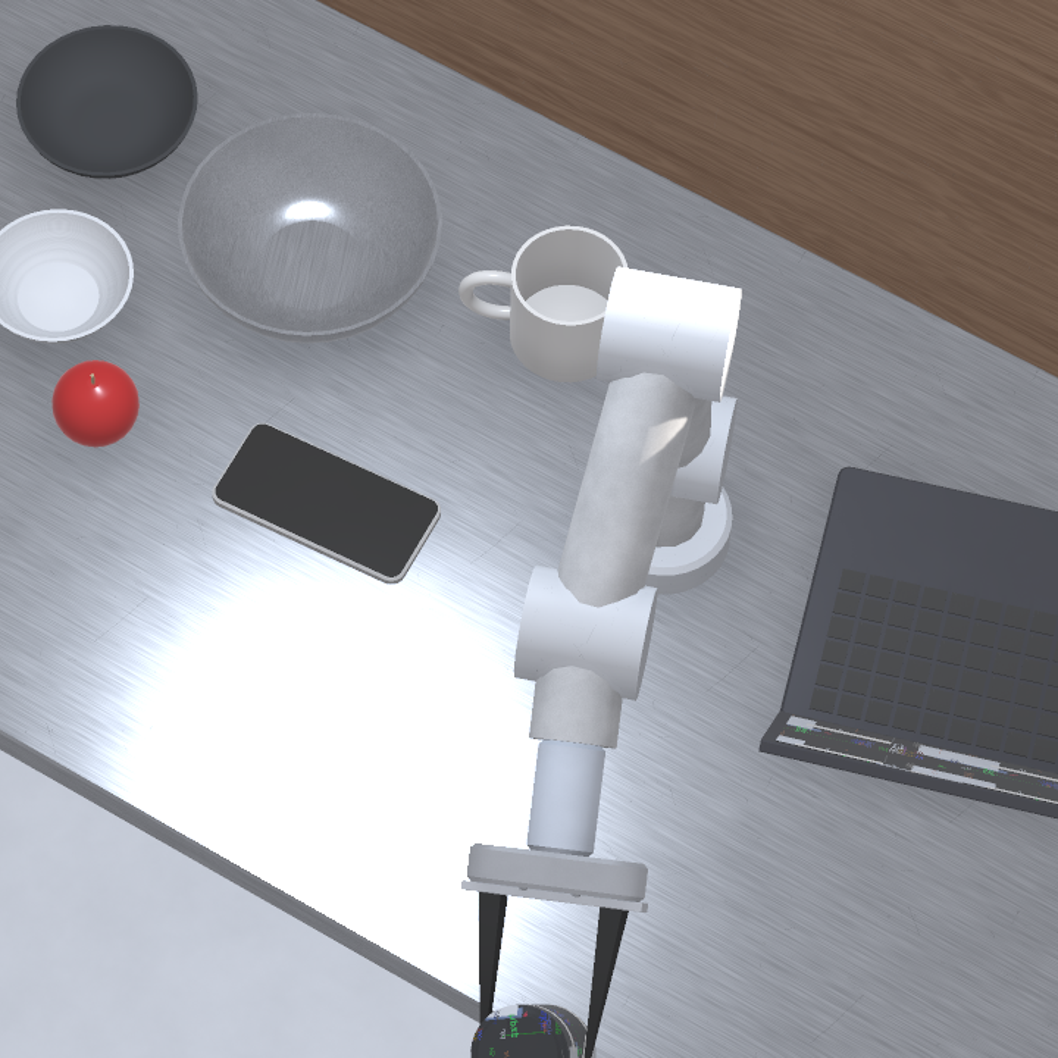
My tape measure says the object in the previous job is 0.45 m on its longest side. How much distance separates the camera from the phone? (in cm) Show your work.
Physical size ≈ 14.9 cm
Endpoints: (231, 459), (422, 547)
Apparent size = √((422 - 231)² + (547 - 459)²) = 210 px
Focal length ≈ 4910 px
Depth = focal length · physical size / apparent size = 4910 · 14.9 / 210 = 348.4 cm
